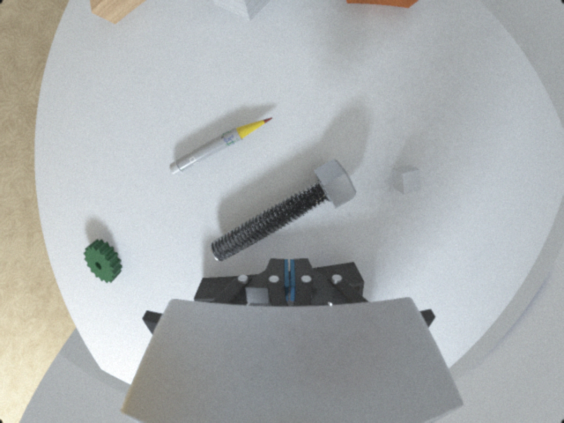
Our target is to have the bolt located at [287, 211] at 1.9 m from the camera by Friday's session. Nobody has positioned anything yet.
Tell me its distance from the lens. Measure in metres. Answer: Estimated at 0.159 m.
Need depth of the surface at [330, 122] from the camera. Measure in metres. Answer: I'd estimate 0.158 m.
